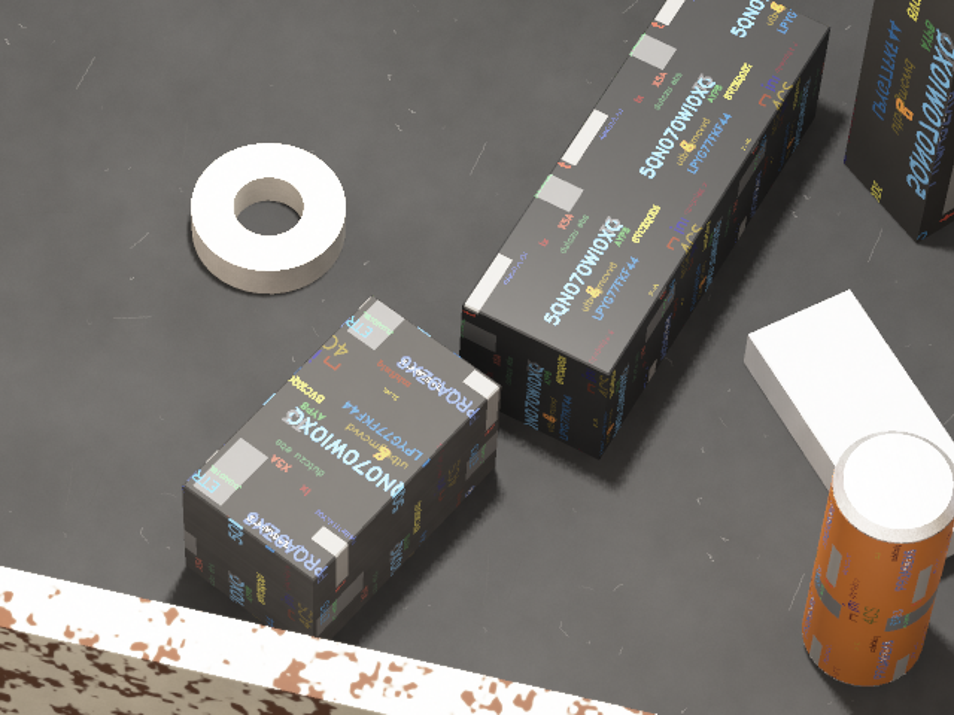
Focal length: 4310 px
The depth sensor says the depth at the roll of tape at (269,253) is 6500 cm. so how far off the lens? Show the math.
6500 cm can't be right, so I'll go by the picture.
Actual size ≈ 6.9 cm
Opposite edges: (191, 218), (345, 218)
Apparent size = 345 - 191 = 154 px
Distance from the camera = focal length · actual size / apparent size = 4310 · 6.9 / 154 = 193.1 cm
